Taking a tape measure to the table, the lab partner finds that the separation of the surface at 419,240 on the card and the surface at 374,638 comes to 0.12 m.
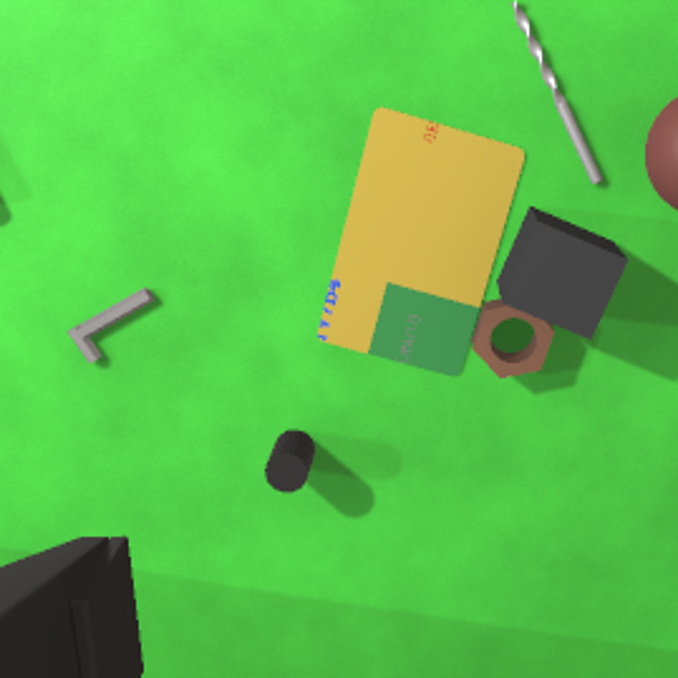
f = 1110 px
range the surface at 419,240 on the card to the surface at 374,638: 0.12 m.
